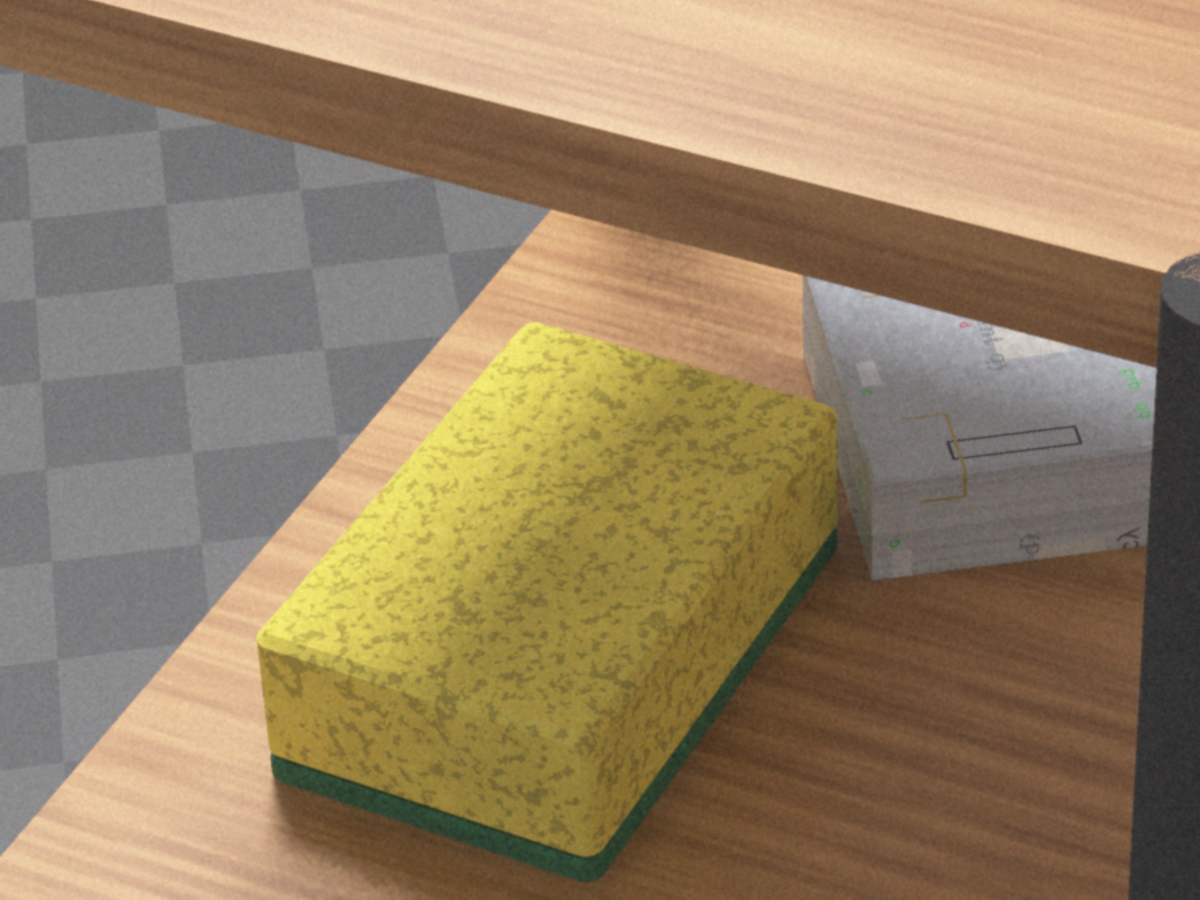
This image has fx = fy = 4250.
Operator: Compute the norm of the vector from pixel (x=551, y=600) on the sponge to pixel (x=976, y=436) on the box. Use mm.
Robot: 108 mm
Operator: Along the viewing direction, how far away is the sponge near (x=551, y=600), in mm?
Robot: 834 mm
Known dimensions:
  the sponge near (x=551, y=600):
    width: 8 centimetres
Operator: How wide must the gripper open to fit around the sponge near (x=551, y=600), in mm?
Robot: 80 mm
